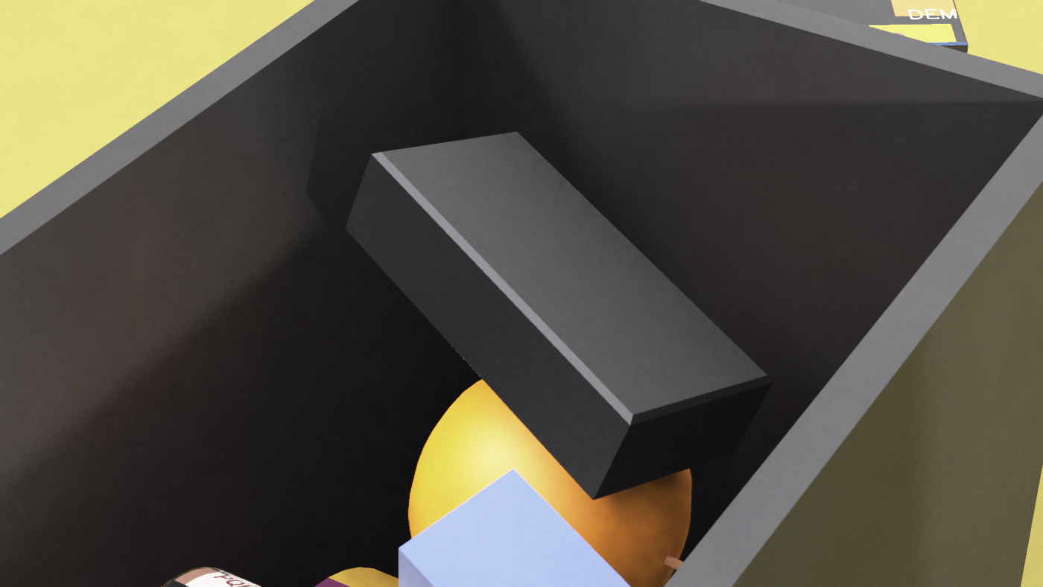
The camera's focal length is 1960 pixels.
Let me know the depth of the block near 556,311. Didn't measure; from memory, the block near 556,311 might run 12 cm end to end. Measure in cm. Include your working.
True span: about 11.3 cm
Edge pixels: (385, 151), (706, 463)
Span in the image = sqrt((706 - 385)^2 + (463 - 151)^2) = 448 px
Depth = focal length * true span / span in the image = 1960 * 11.3 / 448 = 49.4 cm
